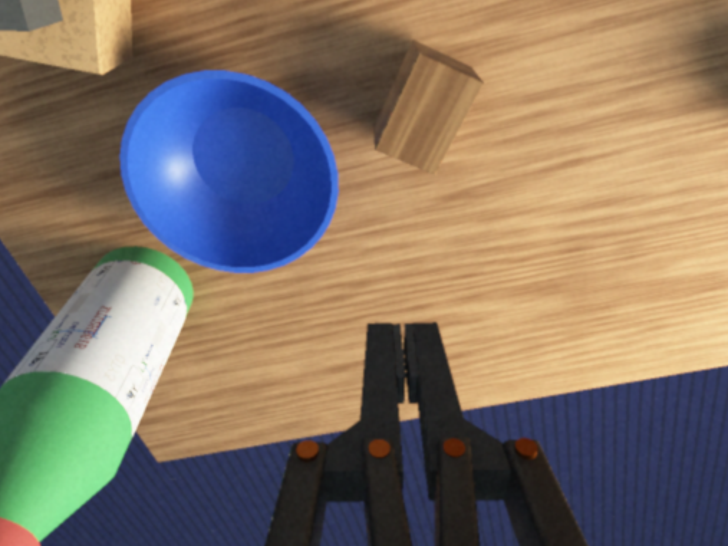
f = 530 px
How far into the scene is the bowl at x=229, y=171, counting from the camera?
approx. 258 mm
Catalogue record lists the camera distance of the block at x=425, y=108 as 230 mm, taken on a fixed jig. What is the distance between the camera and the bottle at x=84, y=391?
approx. 216 mm
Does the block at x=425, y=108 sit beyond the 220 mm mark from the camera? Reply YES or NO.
YES
